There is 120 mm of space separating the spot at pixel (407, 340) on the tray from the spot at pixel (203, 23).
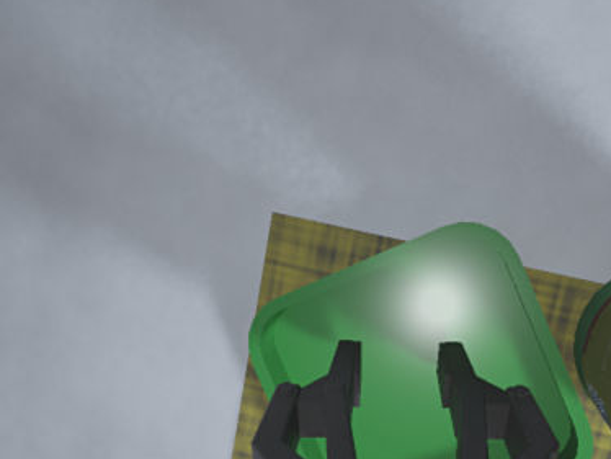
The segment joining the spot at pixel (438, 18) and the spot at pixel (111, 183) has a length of 121 mm.
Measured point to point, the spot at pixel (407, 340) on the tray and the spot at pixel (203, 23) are 120 mm apart.
